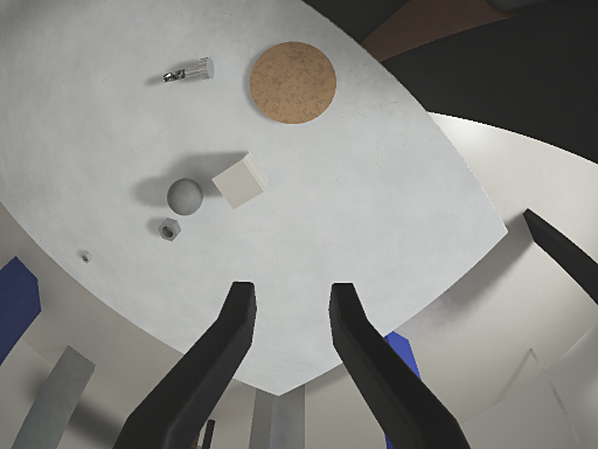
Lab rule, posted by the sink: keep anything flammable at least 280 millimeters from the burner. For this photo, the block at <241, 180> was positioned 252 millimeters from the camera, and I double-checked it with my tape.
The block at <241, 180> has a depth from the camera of 252 millimeters.
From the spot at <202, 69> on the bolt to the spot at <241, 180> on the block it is 122 millimeters.
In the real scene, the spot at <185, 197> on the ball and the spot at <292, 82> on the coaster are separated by 165 millimeters, point to point.
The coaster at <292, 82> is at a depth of 238 millimeters.
